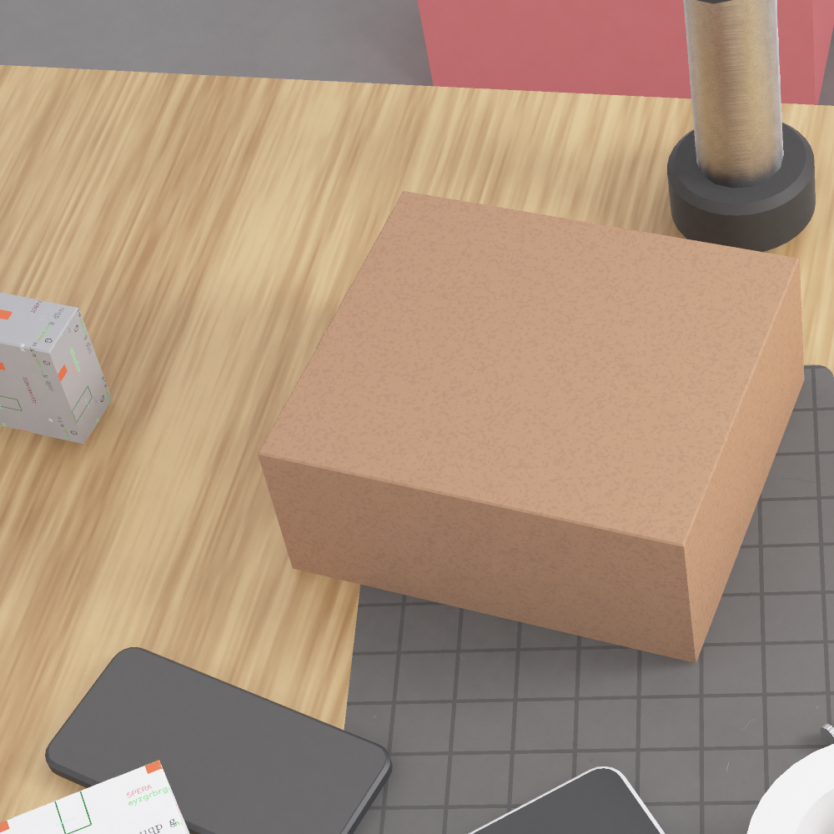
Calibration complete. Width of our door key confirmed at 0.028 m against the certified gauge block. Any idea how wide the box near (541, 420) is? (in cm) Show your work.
Depth ≈ 107.0 cm
Edges: (311, 358), (771, 466)
Size in pixels = √((771 - 311)² + (466 - 358)²) = 473 px
Focal length ≈ 2370 px
Actual size = depth · size in pixels / focal length = 107.0 · 473 / 2370 = 21.4 cm
